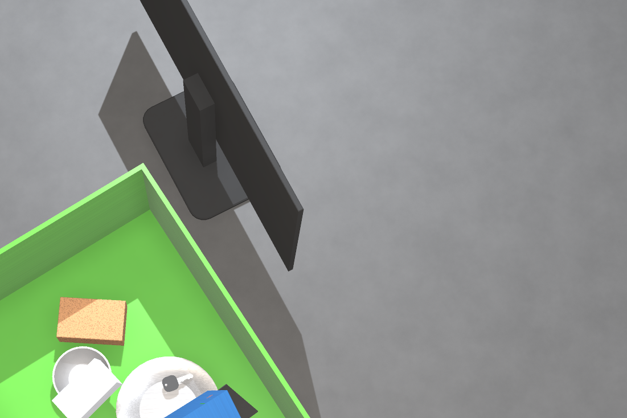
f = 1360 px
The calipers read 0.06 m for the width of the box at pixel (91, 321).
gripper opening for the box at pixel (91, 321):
0.06 m
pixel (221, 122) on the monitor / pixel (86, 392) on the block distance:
0.39 m
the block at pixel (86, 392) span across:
0.05 m
